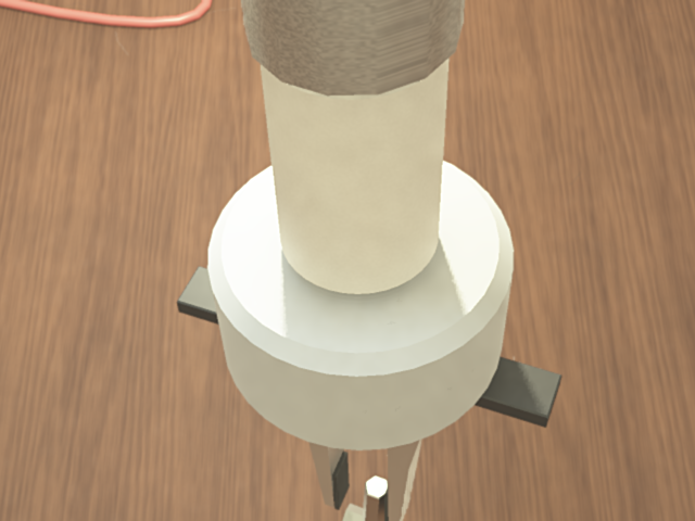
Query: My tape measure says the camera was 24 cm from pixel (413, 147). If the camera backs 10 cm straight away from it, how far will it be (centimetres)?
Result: 34
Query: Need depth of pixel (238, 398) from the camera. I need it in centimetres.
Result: 60
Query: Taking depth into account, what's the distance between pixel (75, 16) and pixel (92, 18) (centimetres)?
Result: 1.2
